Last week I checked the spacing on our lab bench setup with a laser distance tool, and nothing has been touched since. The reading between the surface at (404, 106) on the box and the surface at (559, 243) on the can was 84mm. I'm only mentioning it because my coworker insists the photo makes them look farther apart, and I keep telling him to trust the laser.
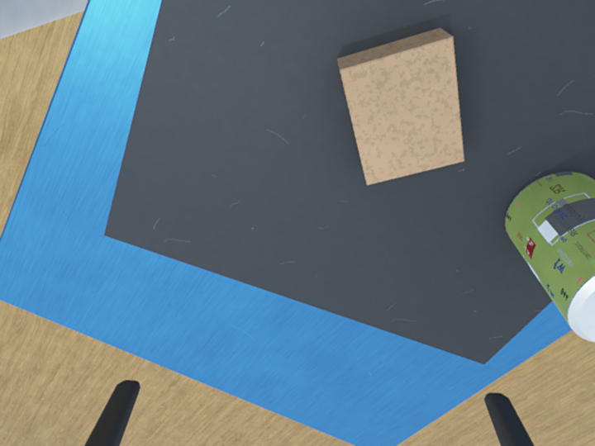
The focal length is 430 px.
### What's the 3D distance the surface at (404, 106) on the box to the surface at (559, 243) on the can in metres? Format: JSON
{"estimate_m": 0.084}

